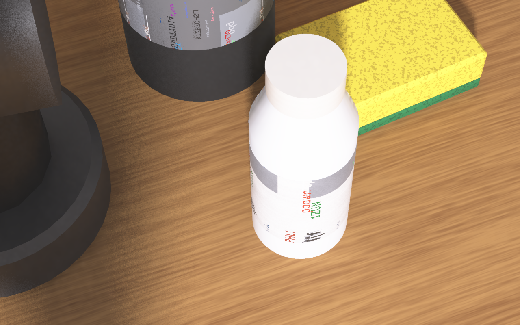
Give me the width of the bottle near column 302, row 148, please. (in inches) Maybe 1.7 inches.
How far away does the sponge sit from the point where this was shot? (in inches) Depth: 18.5 inches.
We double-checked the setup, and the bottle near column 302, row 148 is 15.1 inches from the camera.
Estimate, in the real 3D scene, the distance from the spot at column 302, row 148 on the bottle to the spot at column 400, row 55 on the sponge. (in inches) Straight line: 4.9 inches.
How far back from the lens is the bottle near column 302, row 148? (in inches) The depth is 15.1 inches.
